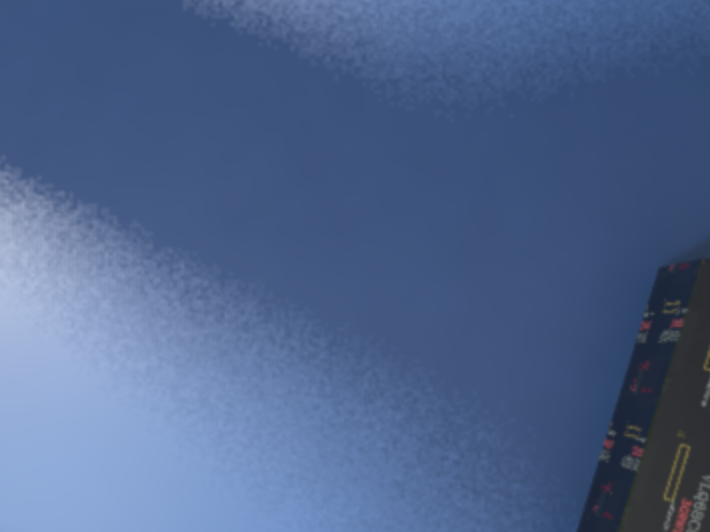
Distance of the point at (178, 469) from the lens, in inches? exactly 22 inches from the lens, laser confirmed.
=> 22 inches
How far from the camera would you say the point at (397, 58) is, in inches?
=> 22.5 inches
